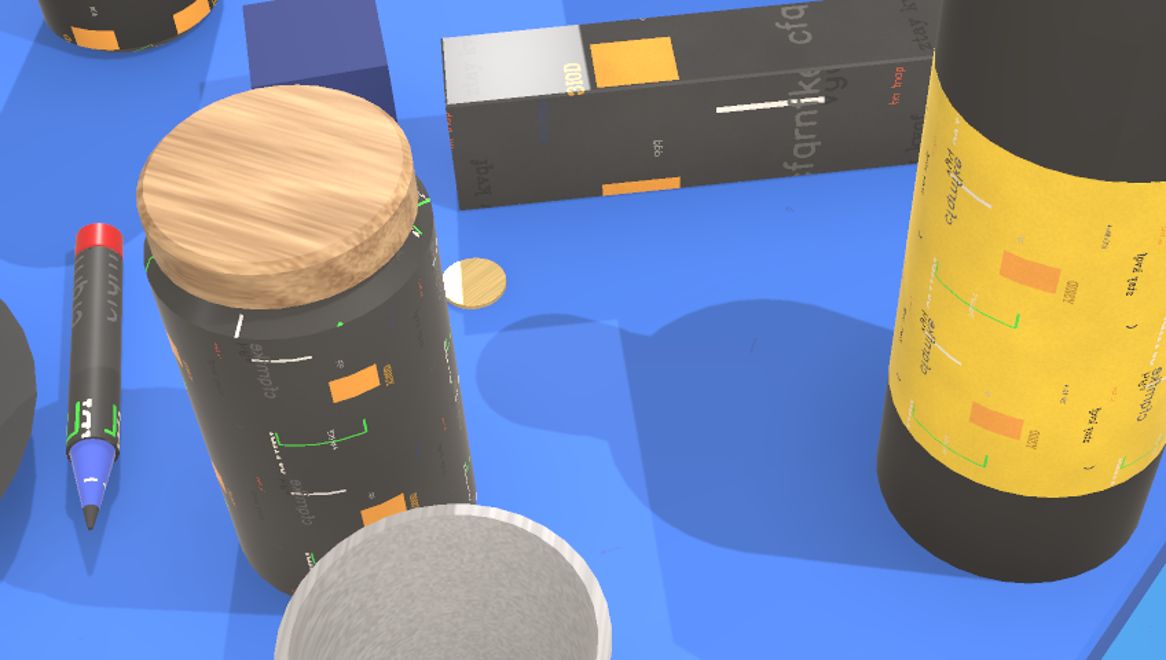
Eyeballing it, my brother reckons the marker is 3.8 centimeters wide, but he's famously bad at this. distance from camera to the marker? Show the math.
Actual size ≈ 1.5 cm
Opposite edges: (69, 375), (120, 377)
Apparent size = √((120 - 69)² + (377 - 375)²) = 51 px
Focal length ≈ 1650 px
Depth = focal length · actual size / apparent size = 1650 · 1.5 / 51 = 48.5 cm
